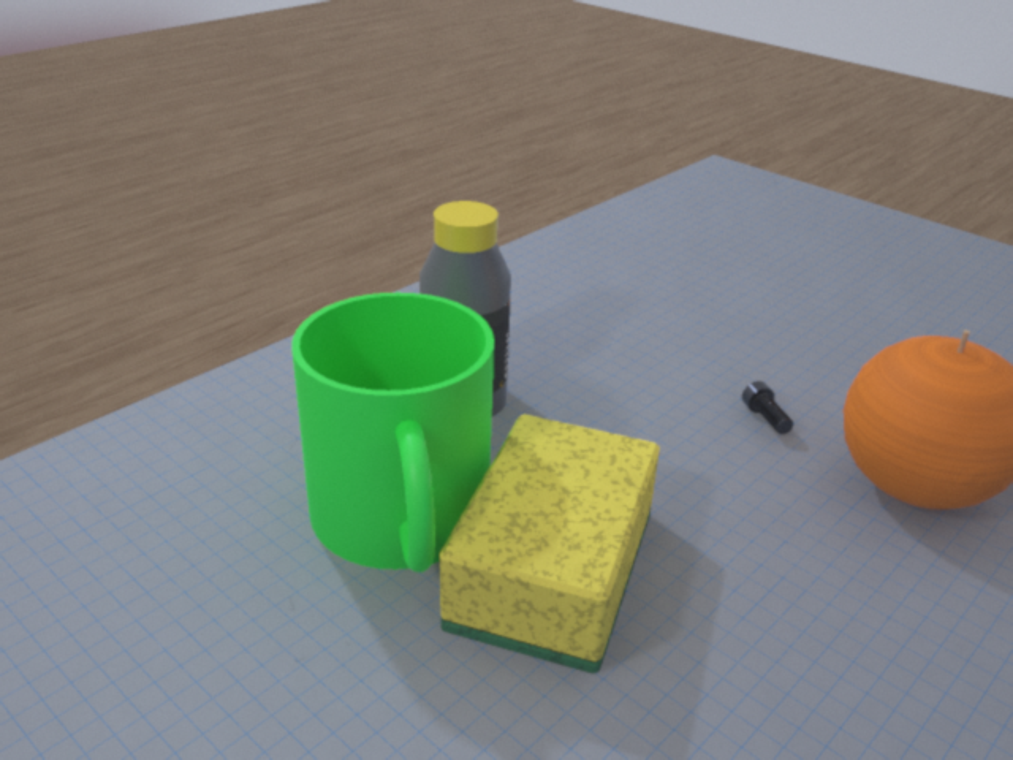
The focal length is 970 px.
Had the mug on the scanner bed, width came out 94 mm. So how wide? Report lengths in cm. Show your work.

Real span = 9.4 cm (given)
Answer: 9.4 cm
